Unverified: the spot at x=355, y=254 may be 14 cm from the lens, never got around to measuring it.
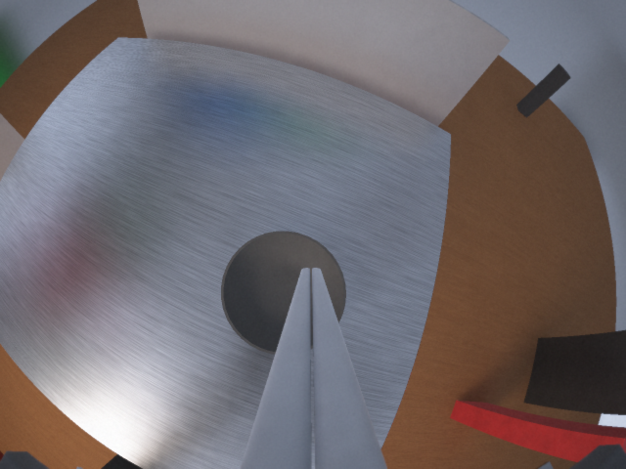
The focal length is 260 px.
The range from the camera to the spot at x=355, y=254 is 34 cm.
